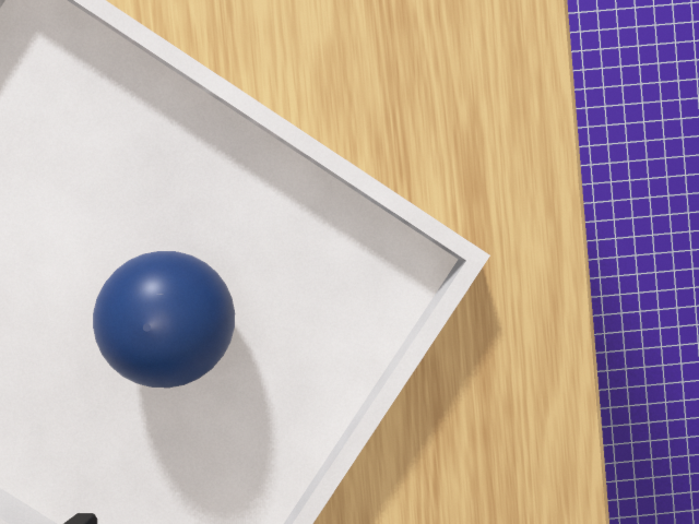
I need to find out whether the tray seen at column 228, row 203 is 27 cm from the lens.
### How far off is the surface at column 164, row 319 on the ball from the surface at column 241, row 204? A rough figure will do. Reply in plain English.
Just about 6 cm.

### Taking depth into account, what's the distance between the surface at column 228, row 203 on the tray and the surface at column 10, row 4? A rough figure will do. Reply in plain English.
Close to 10 cm.

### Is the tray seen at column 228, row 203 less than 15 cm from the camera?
No.

